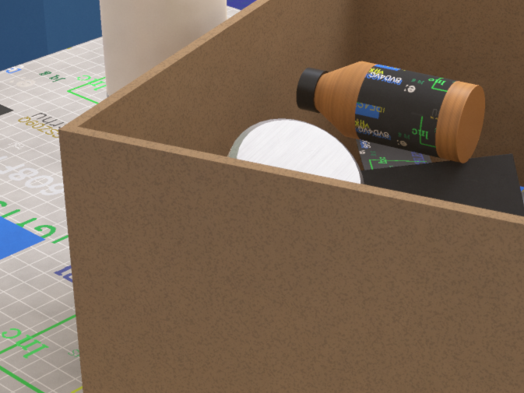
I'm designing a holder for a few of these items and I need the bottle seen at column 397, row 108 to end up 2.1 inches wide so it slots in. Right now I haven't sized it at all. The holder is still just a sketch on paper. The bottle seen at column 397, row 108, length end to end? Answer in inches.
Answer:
approx. 5.1 inches
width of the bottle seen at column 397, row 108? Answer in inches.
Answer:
approx. 2 inches
